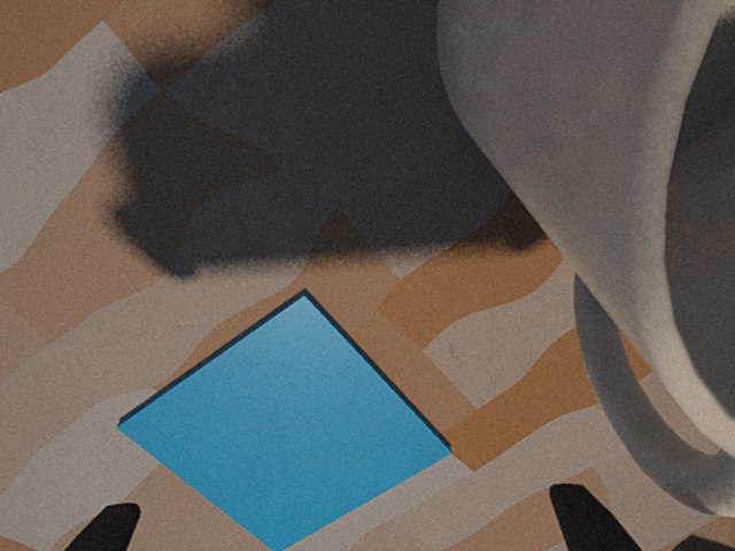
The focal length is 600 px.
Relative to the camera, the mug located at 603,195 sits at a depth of 6 centimeters.
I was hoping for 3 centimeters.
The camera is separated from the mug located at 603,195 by 6 centimeters.
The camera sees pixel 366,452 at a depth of 21 centimeters.
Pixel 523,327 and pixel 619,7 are 14 centimeters apart.
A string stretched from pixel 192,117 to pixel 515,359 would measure 12 centimeters.
